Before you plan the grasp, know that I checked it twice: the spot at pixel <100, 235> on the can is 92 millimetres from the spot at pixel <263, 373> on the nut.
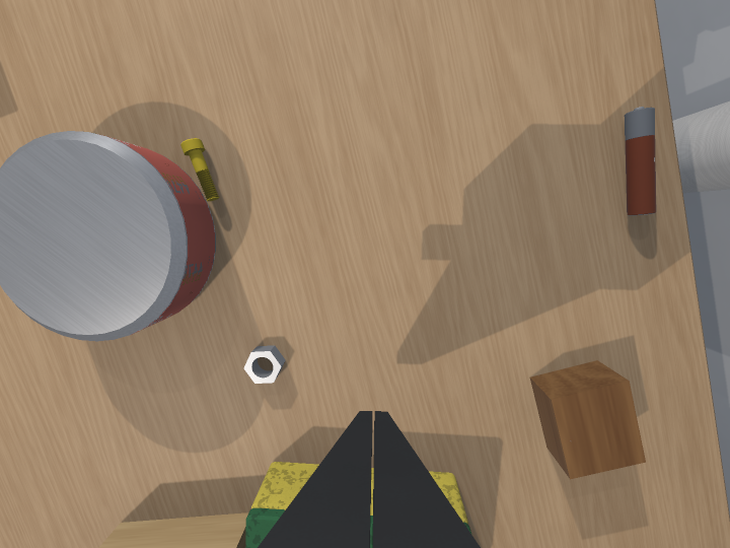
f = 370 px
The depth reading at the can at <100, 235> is 146 millimetres.
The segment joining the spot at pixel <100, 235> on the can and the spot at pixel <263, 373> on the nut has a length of 92 millimetres.
